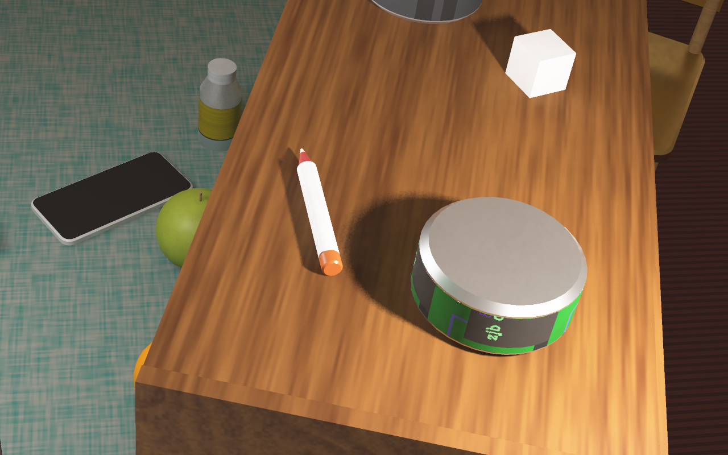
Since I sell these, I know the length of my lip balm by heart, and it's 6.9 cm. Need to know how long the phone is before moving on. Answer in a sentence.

Along its longest axis, the phone measures 15.3 cm.

